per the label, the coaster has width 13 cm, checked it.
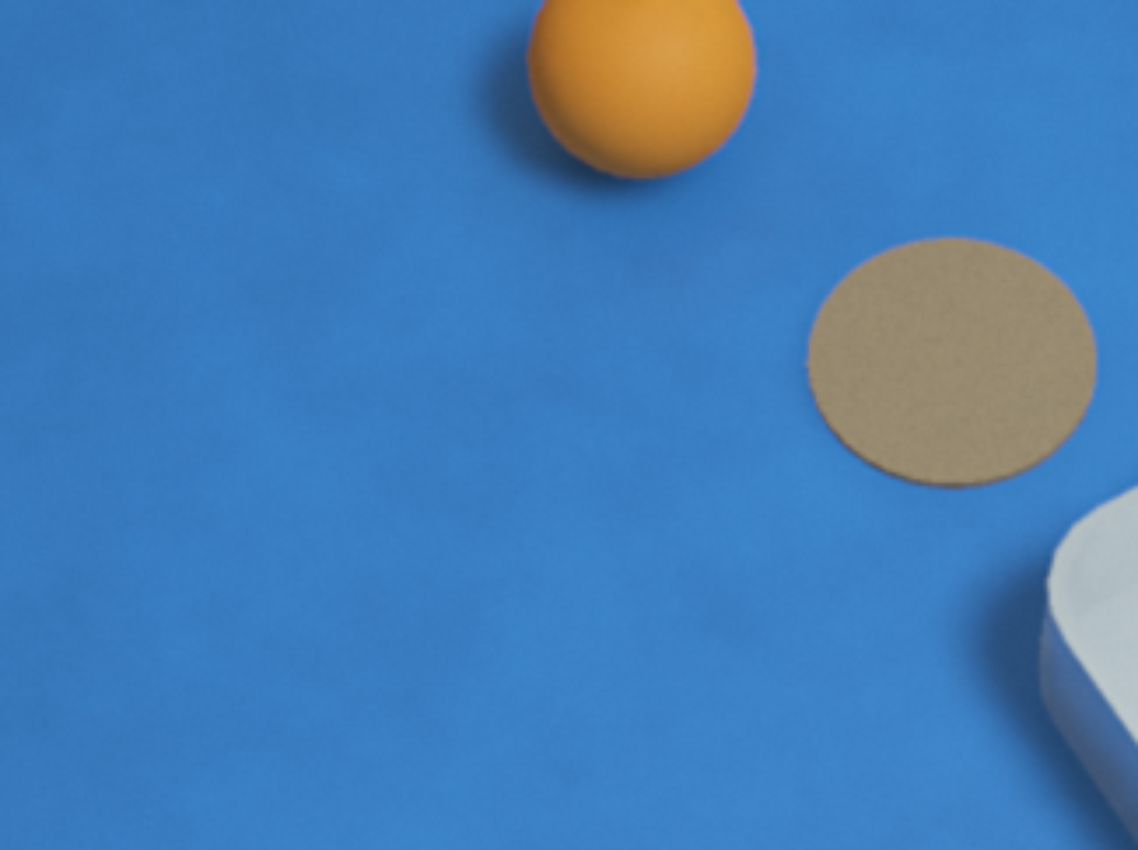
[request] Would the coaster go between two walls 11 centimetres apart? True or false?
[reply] false
